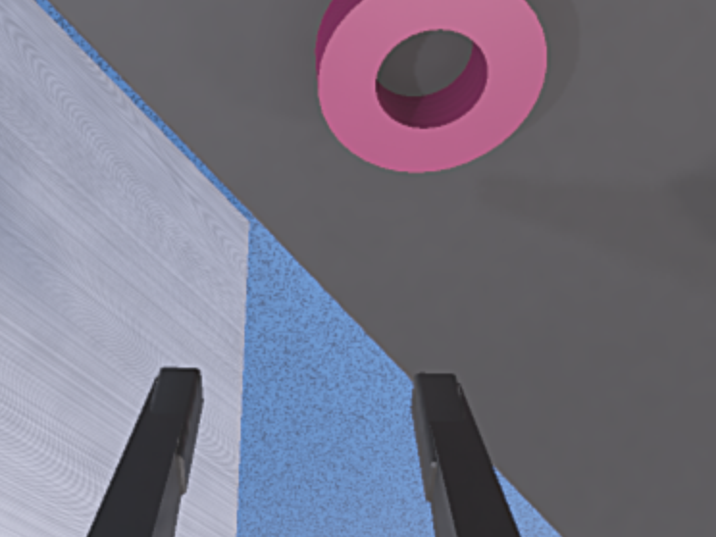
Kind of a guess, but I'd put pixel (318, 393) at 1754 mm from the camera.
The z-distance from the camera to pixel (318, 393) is 1359 mm.
